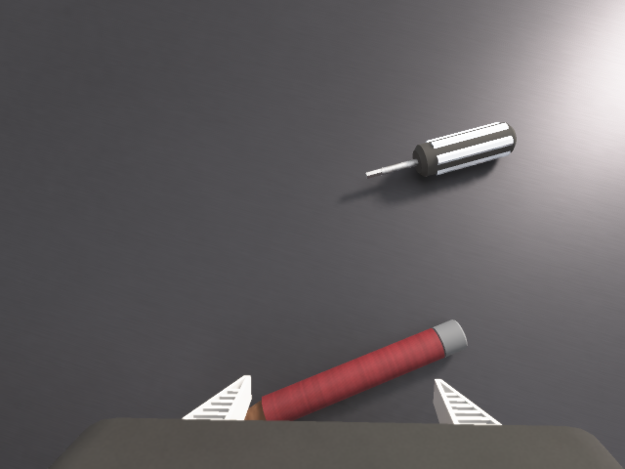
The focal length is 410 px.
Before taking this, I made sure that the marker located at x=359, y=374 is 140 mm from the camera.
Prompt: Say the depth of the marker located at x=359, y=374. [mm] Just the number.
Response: 140

